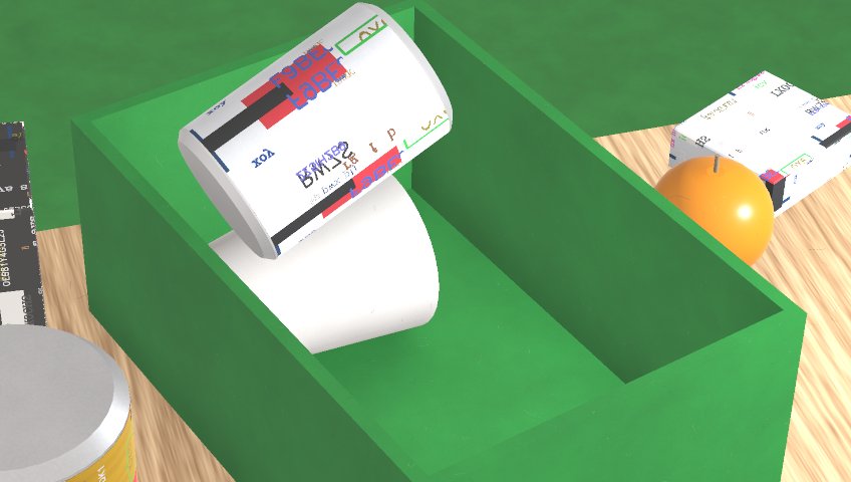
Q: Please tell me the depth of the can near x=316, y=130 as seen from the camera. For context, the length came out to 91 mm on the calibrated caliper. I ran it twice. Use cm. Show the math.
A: Actual size ~ 9.1 cm (given)
Edges: (213, 204), (421, 53)
Size in the image = sqrt((421 - 213)**2 + (204 - 53)**2) = 257 px
Focal length ~ 2280 px
Depth = focal length * actual size / size in the image = 2280 * 9.1 / 257 = 80.7 cm
